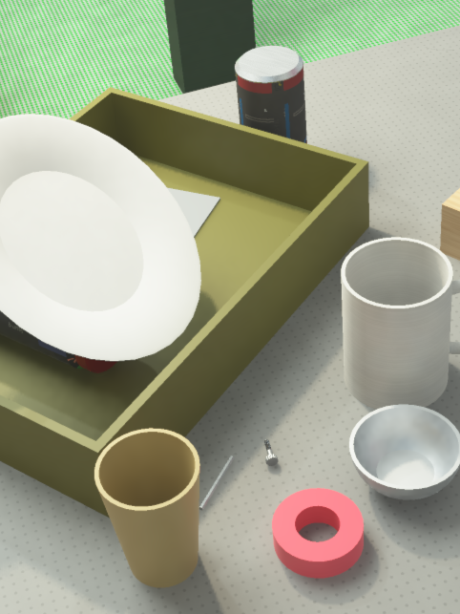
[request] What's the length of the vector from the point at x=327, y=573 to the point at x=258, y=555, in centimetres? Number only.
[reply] 5.3
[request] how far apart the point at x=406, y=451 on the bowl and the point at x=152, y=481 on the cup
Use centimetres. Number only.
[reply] 20.1
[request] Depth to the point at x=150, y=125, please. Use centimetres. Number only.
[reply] 121.6
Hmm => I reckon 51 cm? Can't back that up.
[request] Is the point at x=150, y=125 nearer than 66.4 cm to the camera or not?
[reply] no
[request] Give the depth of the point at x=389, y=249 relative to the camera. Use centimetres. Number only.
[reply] 95.4
